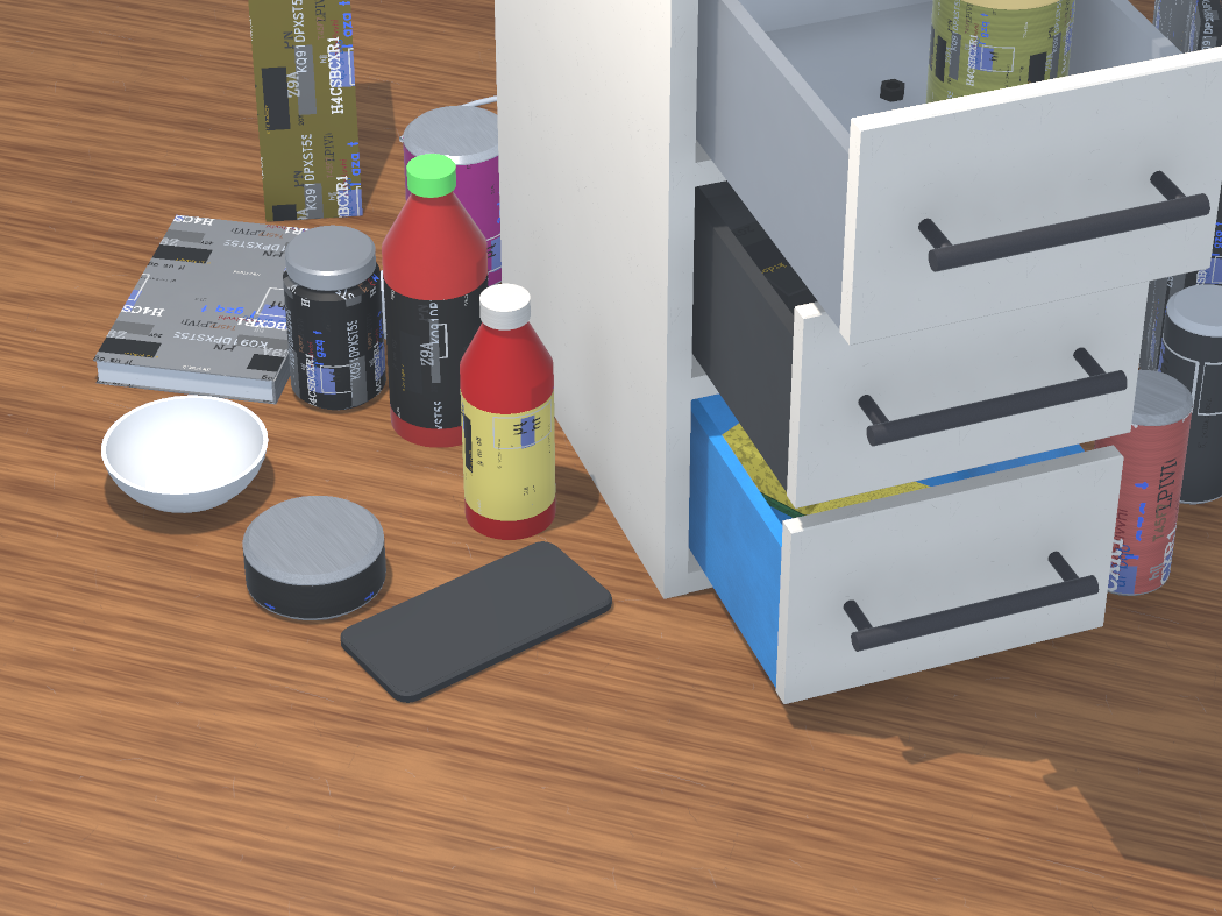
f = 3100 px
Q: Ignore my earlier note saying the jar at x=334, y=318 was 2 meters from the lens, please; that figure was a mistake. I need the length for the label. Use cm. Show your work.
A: Distance from the camera ≈ 199.8 cm
Edges: (328, 225), (341, 409)
Size in the image = sqrt((341 - 328)^2 + (409 - 225)^2) = 184 px
Actual size = distance from the camera * size in the image / focal length = 199.8 * 184 / 3100 = 11.9 cm
